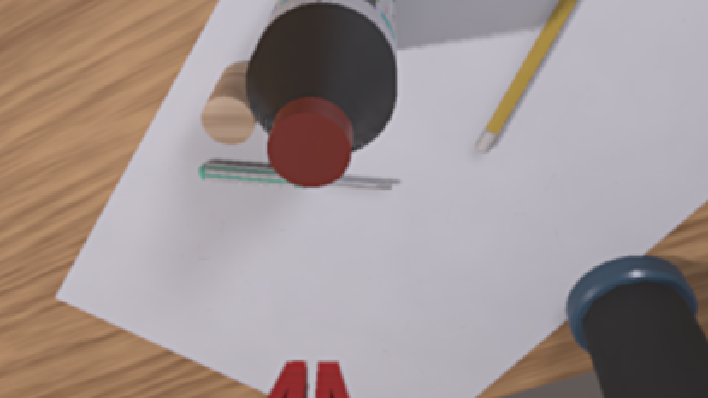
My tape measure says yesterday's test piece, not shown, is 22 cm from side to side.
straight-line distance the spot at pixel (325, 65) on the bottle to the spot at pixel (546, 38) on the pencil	17.9 cm.
